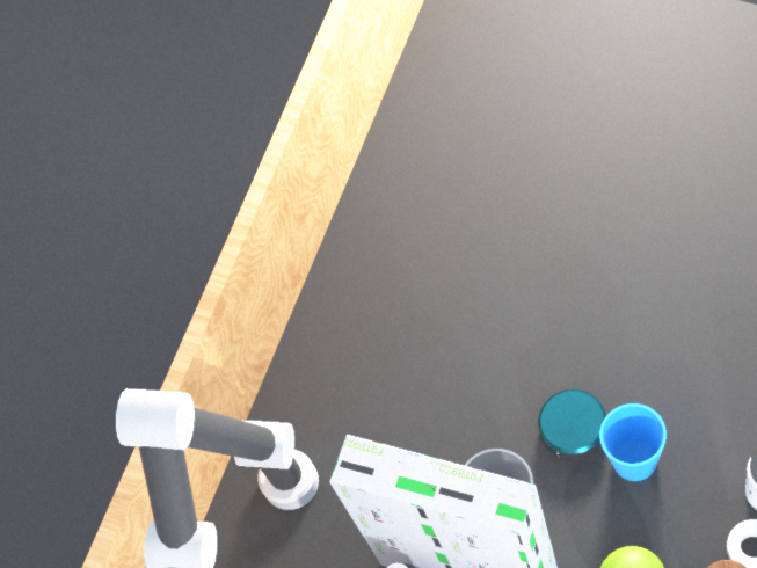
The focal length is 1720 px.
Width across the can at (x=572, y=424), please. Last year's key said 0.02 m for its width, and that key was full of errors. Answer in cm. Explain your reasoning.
Distance from the camera ≈ 210.8 cm
Edge pixels: (538, 425), (601, 425)
Size in the image = 601 - 538 = 63 px
Real size = distance from the camera · size in the image / focal length = 210.8 · 63 / 1720 = 7.7 cm
